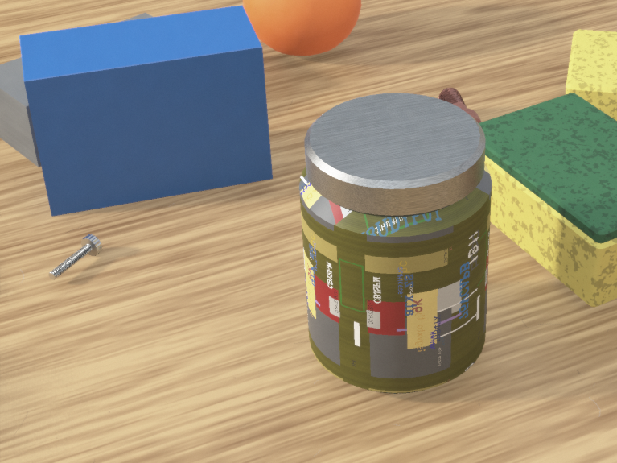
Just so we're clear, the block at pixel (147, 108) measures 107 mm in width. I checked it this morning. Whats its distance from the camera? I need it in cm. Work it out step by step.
Actual size ~ 10.7 cm (given)
Endpoints: (33, 126), (264, 87)
Apparent size = sqrt((264 - 33)**2 + (126 - 87)**2) = 234 px
Focal length ~ 1220 px
Distance = focal length * actual size / apparent size = 1220 * 10.7 / 234 = 55.8 cm
